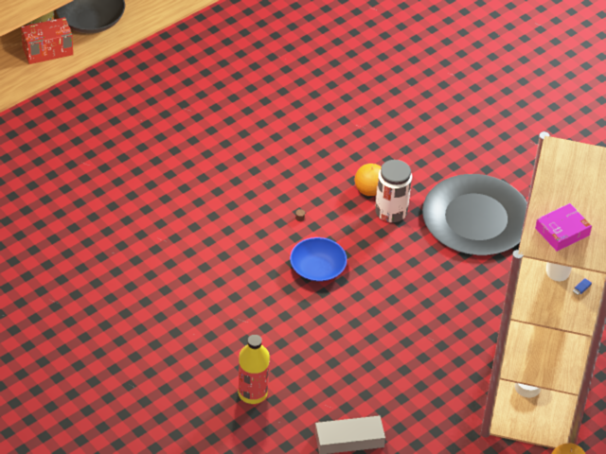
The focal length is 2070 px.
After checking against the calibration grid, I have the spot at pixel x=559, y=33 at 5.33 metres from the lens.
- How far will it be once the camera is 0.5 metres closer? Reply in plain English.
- It works out to 4.83 metres.
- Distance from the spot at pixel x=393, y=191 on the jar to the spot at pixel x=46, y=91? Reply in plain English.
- I get 0.94 metres.
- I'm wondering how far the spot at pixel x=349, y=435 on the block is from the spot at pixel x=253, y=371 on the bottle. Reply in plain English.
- Straight line: 0.25 metres.
